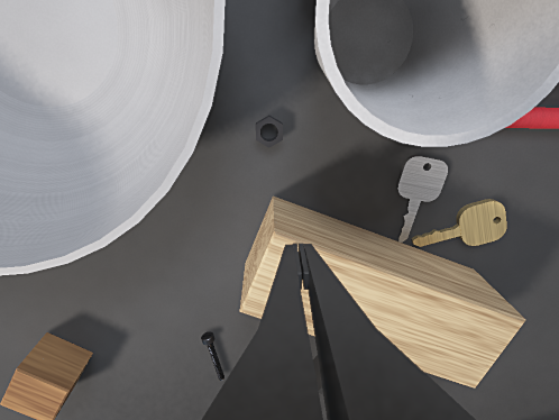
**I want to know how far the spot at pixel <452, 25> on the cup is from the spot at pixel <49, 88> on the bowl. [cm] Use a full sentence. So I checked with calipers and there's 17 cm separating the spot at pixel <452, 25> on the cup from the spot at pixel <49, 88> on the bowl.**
Taking depth into account, the spot at pixel <452, 25> on the cup and the spot at pixel <49, 88> on the bowl are 17 centimeters apart.

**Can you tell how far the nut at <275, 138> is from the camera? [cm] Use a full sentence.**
The nut at <275, 138> has a depth from the camera of 17.1 centimeters.

